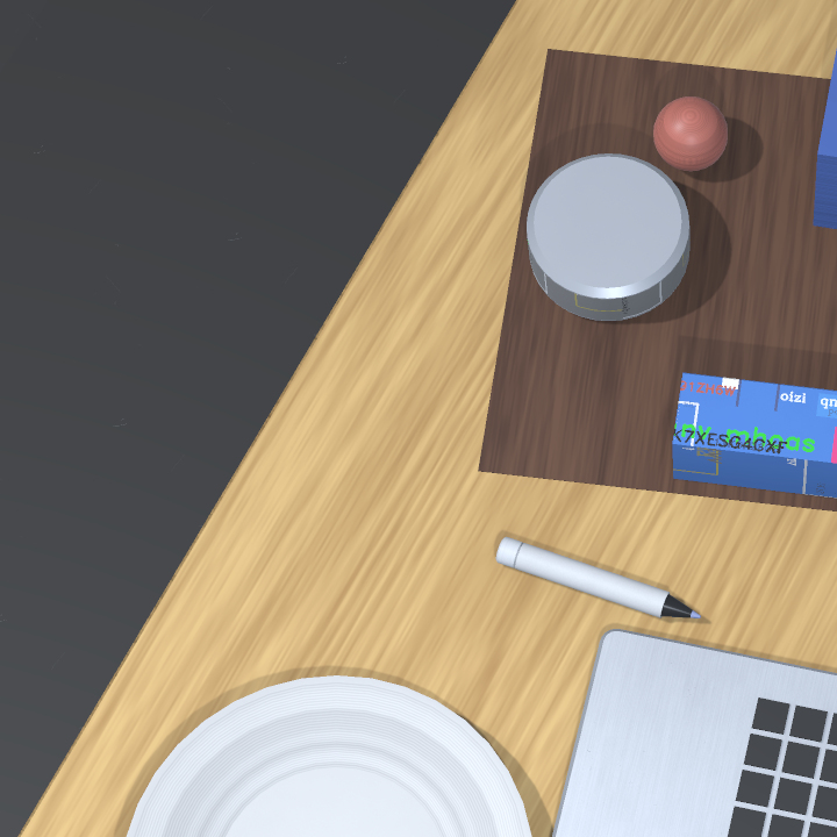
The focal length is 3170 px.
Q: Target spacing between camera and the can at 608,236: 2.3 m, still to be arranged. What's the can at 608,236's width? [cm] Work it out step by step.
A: Distance from the camera ≈ 164.7 cm
Opposite edges: (528, 237), (688, 237)
Span in the image = 688 − 528 = 160 px
Physical span = distance from the camera × span in the image / focal length = 164.7 × 160 / 3170 = 8.3 cm
